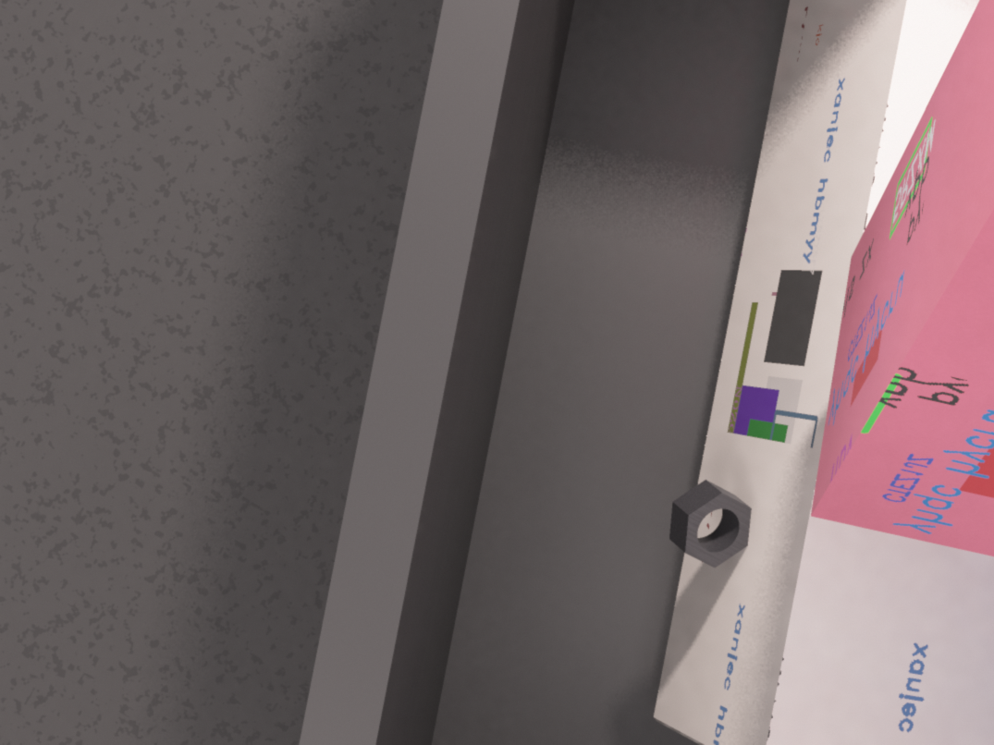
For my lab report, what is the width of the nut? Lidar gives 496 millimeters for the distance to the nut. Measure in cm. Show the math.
Depth ≈ 49.6 cm (your figure)
Edges: (672, 504), (747, 543)
Span in the image = √((747 - 672)² + (543 - 504)²) = 85 px
Focal length ≈ 2410 px
Physical span = depth × span in the image / focal length = 49.6 × 85 / 2410 = 1.7 cm
